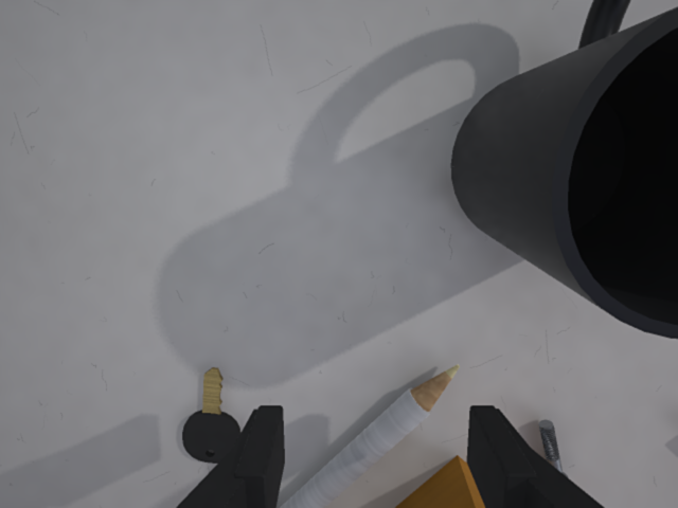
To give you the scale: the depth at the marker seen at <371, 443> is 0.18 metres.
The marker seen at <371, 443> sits 0.18 metres from the camera.
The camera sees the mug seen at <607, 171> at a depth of 0.159 metres.
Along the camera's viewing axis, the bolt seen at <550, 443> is 0.183 metres out.
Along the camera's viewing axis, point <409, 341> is 0.181 metres out.
